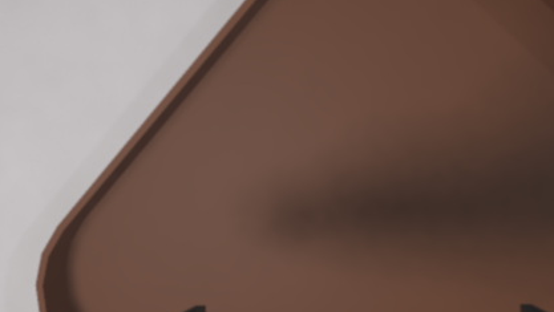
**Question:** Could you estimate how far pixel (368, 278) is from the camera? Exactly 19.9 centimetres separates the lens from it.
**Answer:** 19.9 centimetres

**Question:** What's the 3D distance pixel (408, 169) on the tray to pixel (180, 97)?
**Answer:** 9.5 centimetres

